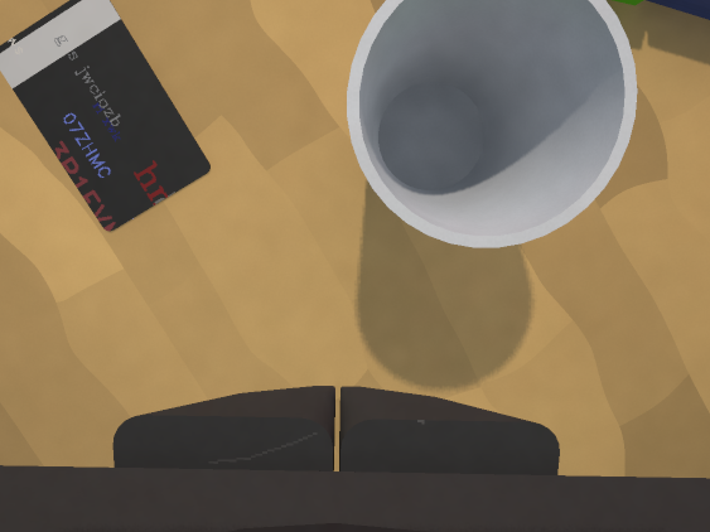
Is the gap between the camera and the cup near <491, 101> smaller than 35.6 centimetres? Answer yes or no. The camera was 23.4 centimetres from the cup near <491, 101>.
yes
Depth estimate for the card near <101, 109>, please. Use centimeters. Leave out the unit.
25
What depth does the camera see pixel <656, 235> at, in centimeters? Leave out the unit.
26.6
